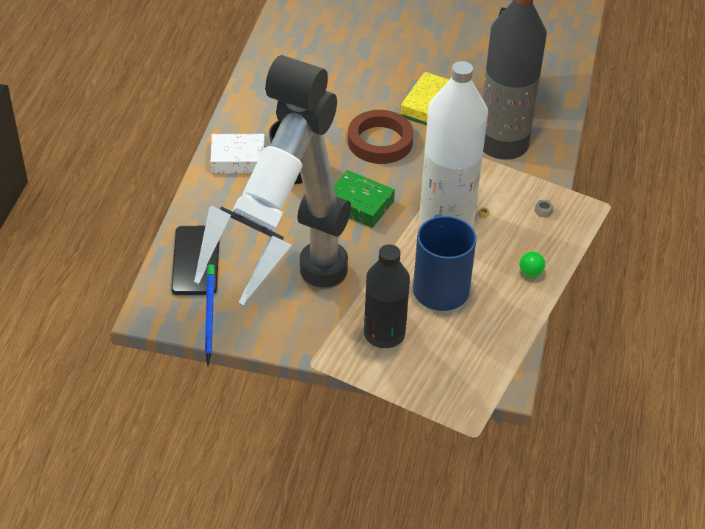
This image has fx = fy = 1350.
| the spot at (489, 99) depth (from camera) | 2.19 m |
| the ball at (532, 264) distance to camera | 2.05 m |
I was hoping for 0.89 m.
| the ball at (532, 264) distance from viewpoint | 2.05 m |
